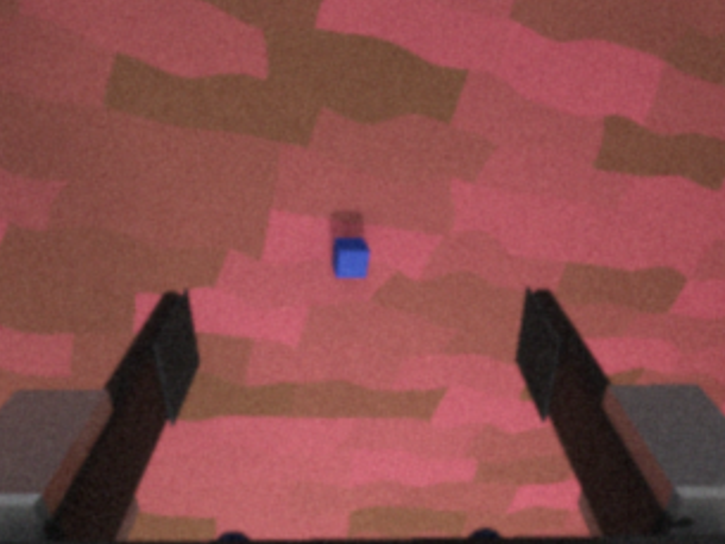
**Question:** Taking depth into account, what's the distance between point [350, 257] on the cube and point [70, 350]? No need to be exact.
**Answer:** 0.21 m.

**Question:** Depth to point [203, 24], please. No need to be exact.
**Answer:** 0.28 m.

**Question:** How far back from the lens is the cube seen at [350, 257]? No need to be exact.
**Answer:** 0.35 m.

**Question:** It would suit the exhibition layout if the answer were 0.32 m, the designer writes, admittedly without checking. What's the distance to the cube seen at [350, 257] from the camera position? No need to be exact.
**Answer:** 0.35 m.

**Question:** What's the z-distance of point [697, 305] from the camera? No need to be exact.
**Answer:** 0.48 m.

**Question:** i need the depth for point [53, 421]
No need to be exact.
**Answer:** 0.09 m.

